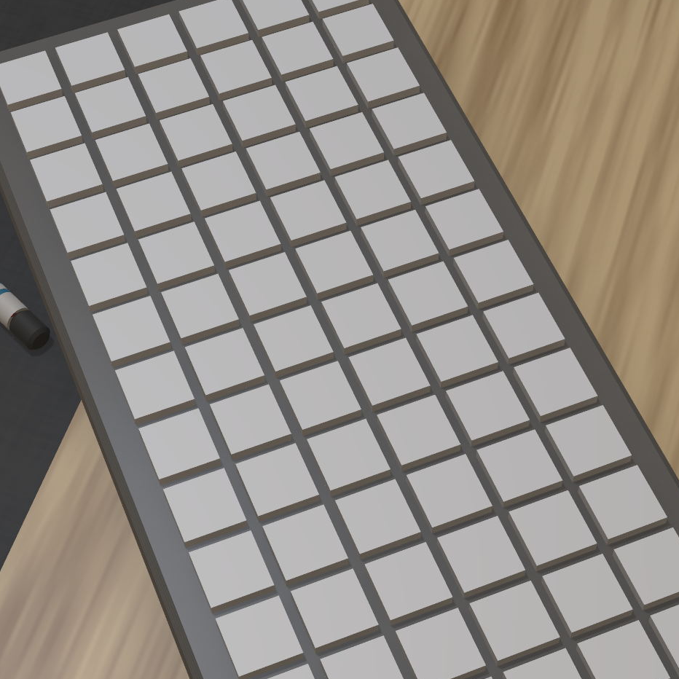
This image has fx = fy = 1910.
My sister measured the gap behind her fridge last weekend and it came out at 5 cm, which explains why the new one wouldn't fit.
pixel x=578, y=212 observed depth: 54 cm
